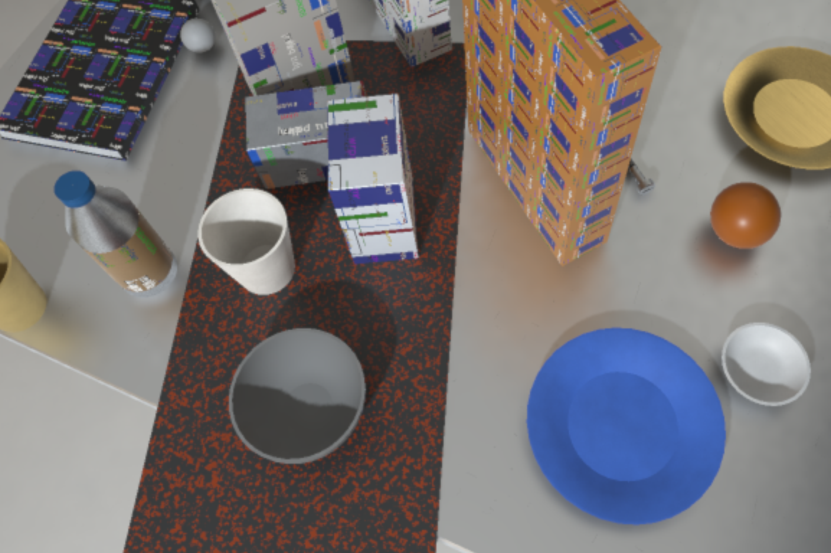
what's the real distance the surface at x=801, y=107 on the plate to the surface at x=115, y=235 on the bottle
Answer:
Somewhere around 72.5 centimeters.
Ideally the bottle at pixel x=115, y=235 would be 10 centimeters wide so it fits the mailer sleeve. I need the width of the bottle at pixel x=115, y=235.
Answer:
It measures about 5.9 centimeters.
